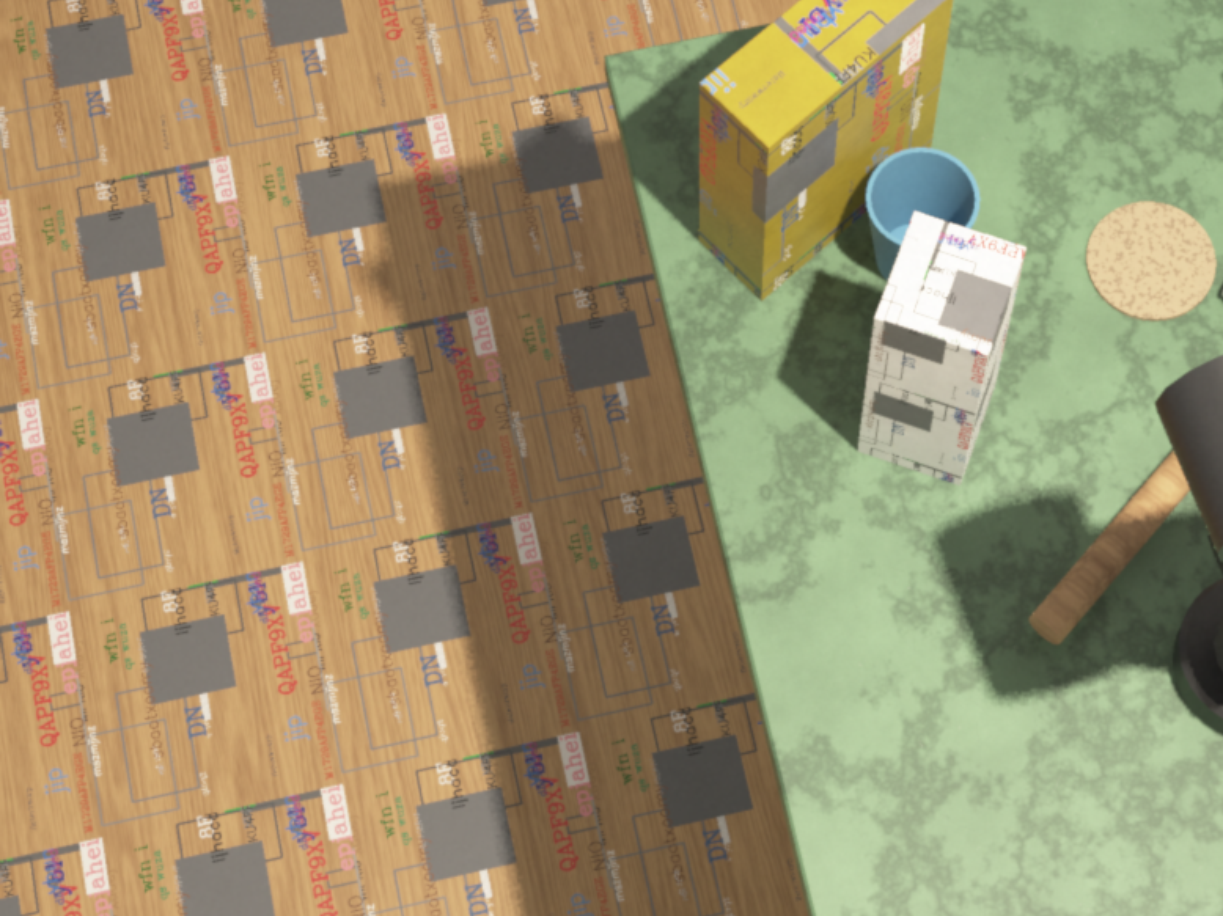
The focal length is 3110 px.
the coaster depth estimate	2.07 m
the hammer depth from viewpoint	1.98 m
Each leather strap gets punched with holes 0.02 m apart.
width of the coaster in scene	0.08 m
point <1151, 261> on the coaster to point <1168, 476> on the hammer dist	0.16 m
